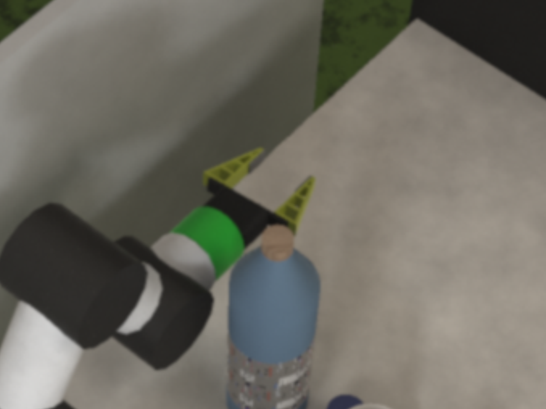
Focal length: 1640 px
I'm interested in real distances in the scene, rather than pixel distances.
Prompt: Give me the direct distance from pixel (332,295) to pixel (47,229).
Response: 48 centimetres.

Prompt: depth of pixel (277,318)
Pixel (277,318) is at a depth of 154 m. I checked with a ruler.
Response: 154 m can't be right. It looks like about 154 centimetres.

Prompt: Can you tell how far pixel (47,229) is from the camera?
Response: 145 centimetres.

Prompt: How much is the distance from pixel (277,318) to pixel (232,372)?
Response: 15 centimetres.

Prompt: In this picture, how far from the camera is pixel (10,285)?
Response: 146 centimetres.

